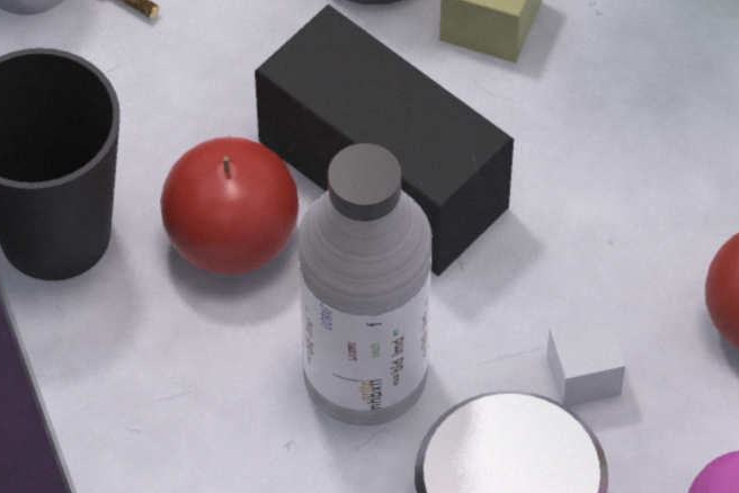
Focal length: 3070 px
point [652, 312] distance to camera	1.42m
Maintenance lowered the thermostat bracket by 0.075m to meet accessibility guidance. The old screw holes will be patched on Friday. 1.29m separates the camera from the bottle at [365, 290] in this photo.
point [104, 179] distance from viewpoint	1.37m
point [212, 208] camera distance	1.39m
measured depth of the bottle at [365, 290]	1.29m
